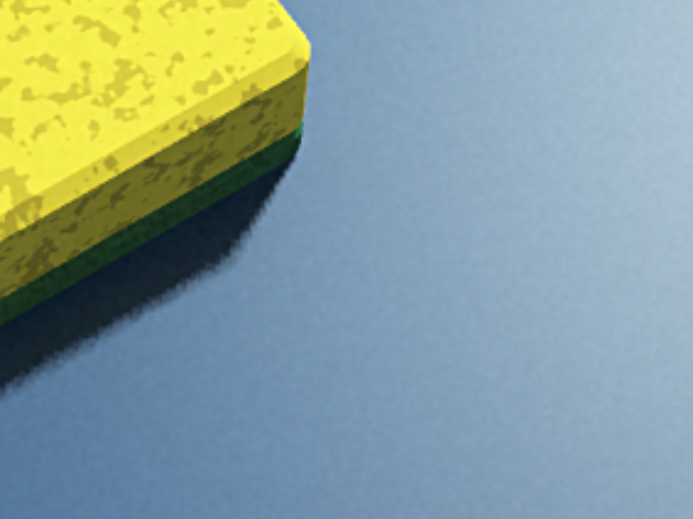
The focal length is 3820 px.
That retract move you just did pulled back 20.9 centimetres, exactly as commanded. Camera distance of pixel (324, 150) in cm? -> In camera coordinates, pixel (324, 150) has a depth of 47.1 centimetres.
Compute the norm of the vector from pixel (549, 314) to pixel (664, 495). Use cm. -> The distance from pixel (549, 314) to pixel (664, 495) is 2.7 centimetres.
